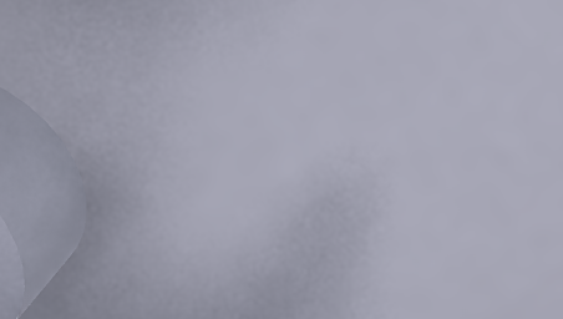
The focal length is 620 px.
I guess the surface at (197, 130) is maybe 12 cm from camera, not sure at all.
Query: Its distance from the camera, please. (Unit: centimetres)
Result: 24.5
